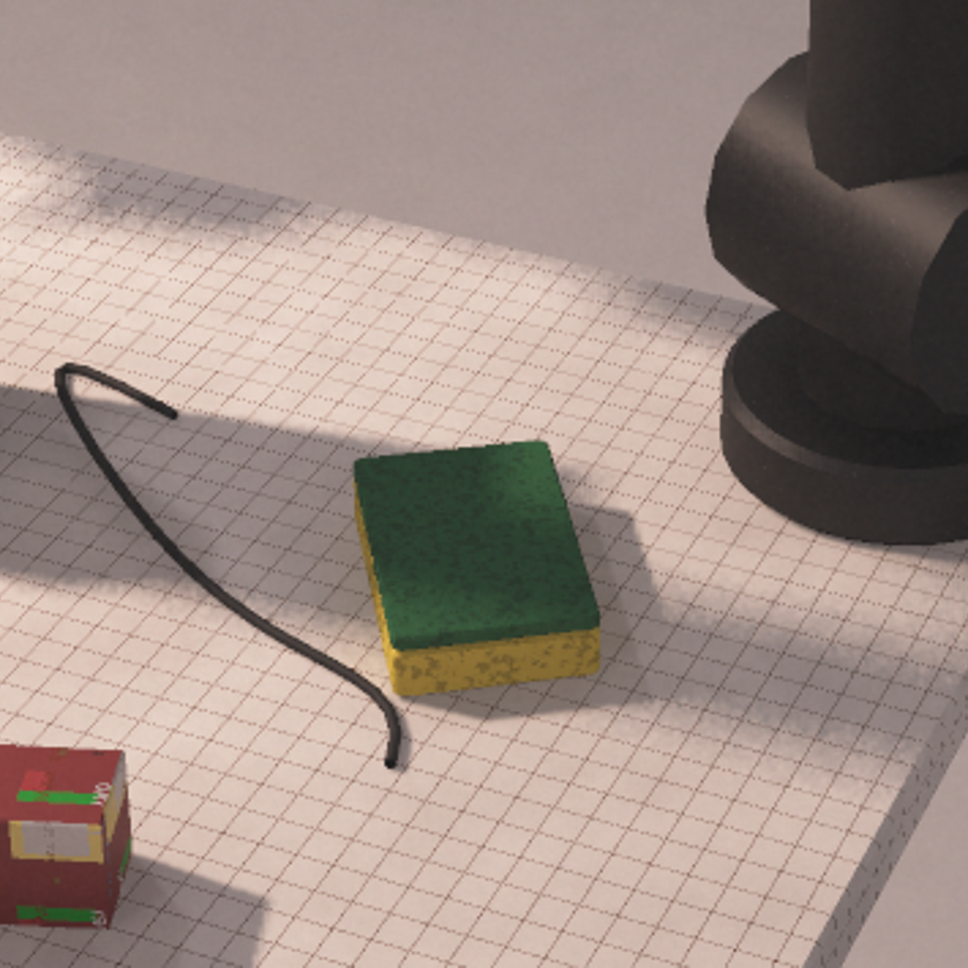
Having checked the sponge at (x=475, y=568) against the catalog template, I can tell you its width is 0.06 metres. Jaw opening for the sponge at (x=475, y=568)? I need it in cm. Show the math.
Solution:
Physical size = 6.0 cm (as stated)
So the width is 6.0 cm.
